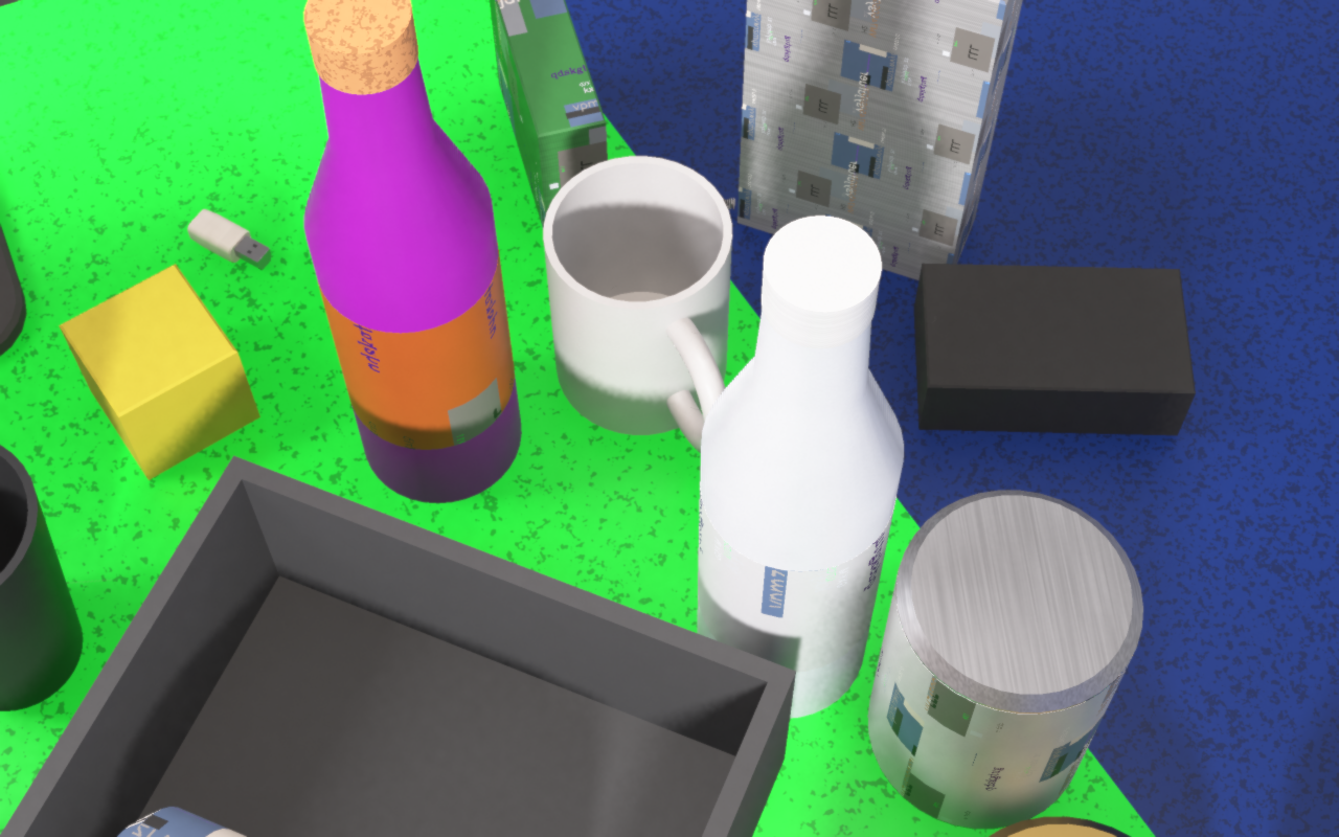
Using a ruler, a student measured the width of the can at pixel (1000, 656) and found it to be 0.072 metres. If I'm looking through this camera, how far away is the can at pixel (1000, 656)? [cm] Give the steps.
Real size = 7.2 cm (as stated)
Edges: (890, 607), (1105, 711)
Size in pixels = √((1105 - 890)² + (711 - 607)²) = 239 px
Focal length ≈ 1970 px
Distance = focal length · real size / size in pixels = 1970 · 7.2 / 239 = 59.3 cm
